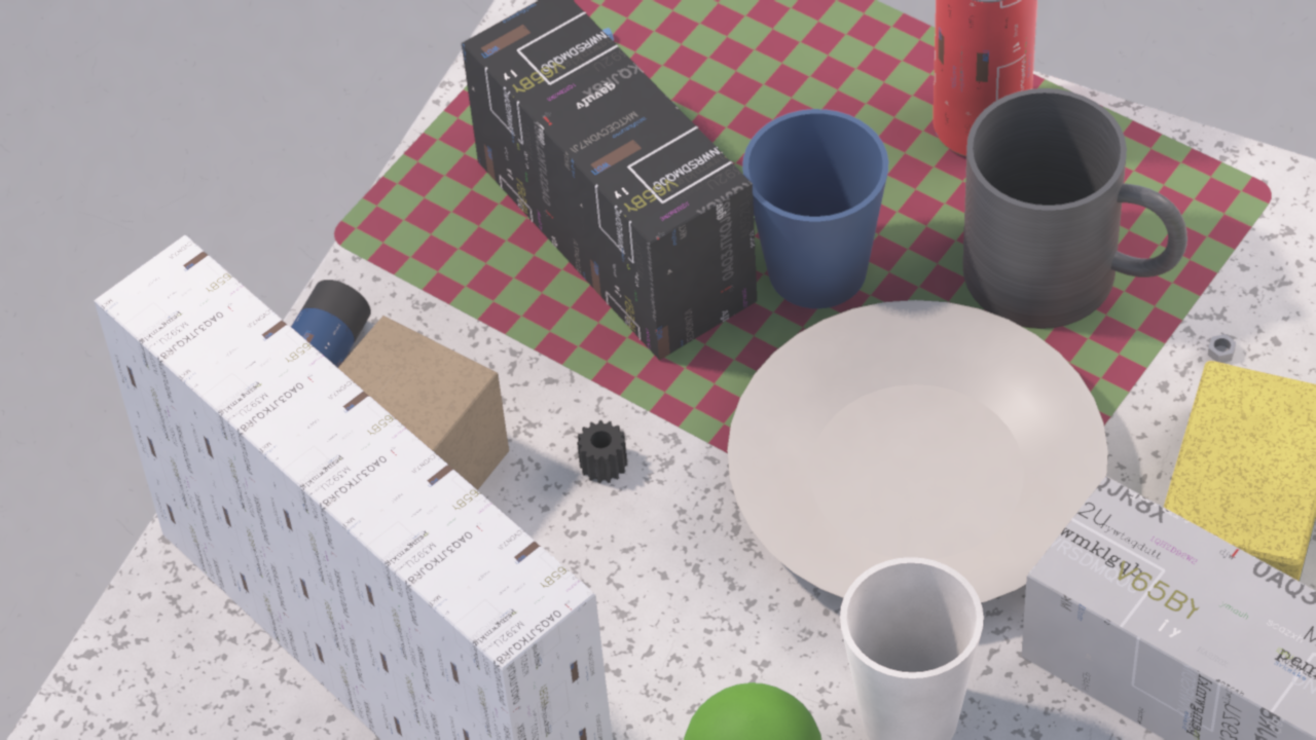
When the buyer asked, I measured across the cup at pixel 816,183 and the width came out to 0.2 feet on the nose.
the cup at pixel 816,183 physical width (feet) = 0.2
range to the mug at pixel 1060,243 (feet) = 5.3
